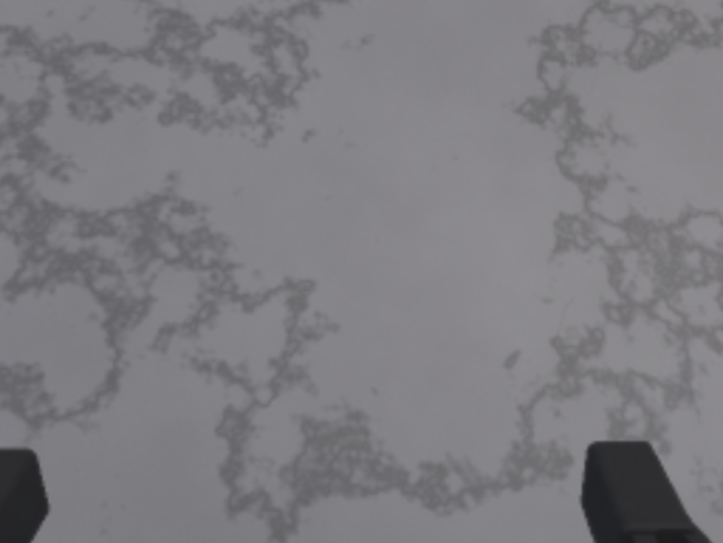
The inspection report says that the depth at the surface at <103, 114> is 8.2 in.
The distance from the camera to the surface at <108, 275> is 7.6 in.
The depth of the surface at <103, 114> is 8.2 in.
